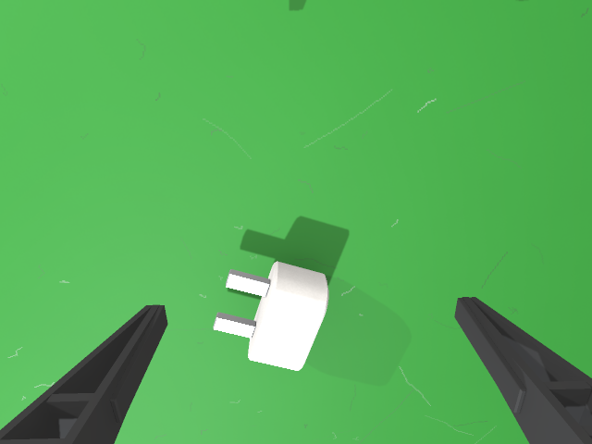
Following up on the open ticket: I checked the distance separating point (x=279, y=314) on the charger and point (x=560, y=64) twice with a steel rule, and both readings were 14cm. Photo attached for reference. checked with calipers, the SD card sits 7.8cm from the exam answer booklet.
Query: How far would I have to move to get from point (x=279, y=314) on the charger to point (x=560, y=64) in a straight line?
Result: 14cm
